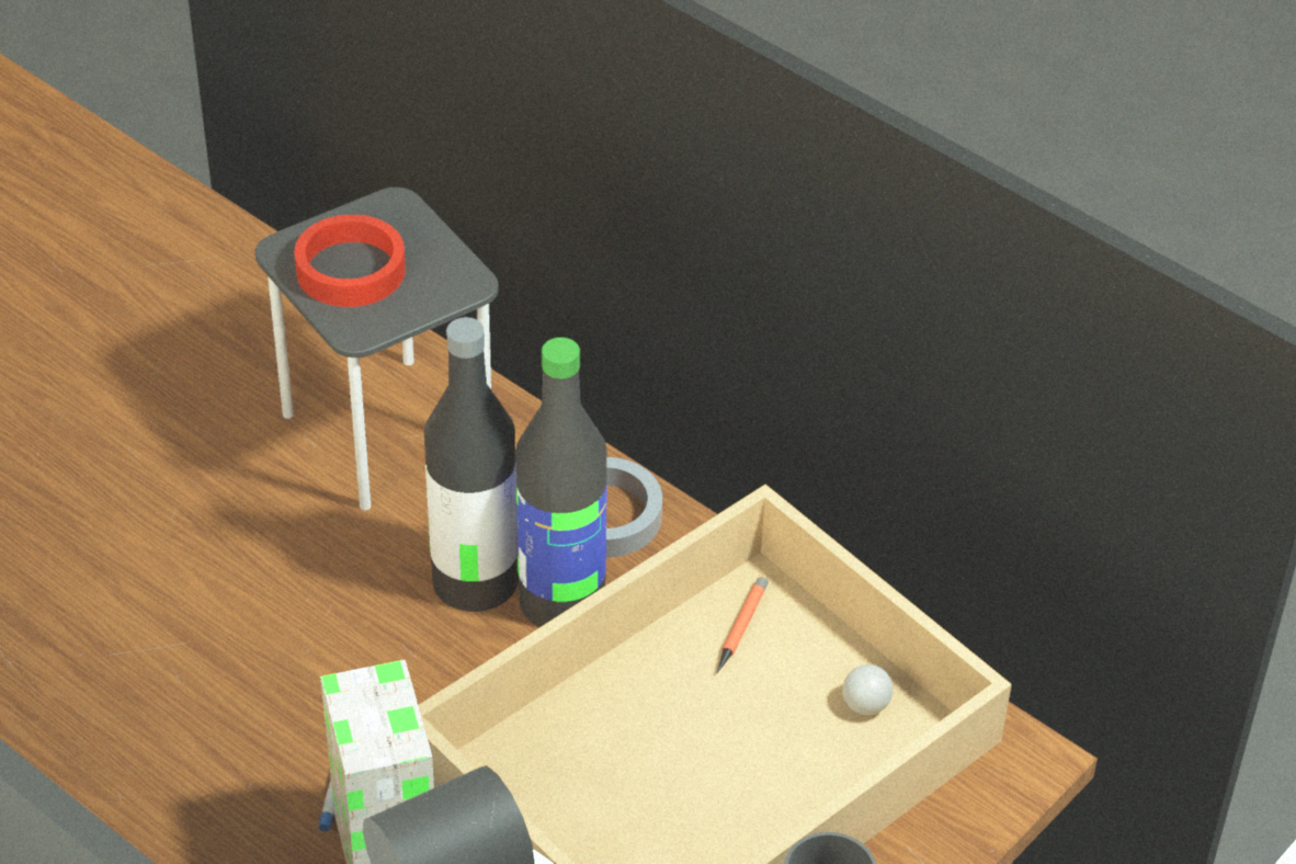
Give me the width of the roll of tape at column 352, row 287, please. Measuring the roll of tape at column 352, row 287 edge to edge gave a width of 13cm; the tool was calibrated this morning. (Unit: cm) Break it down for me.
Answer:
Physical size = 13.0 cm (from the question)
So the width is 13.0 cm.
